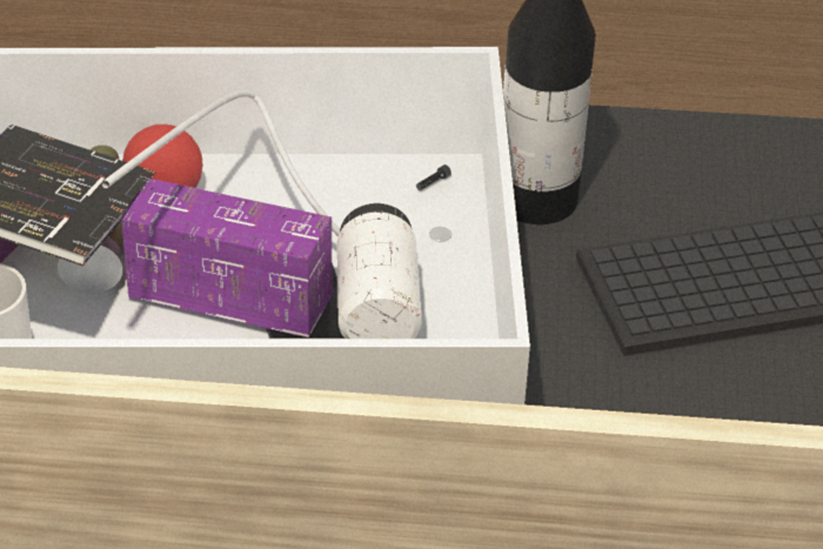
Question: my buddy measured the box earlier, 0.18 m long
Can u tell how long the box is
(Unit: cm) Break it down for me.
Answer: True size ~ 18.0 cm, as given
So the length is 18.0 cm.
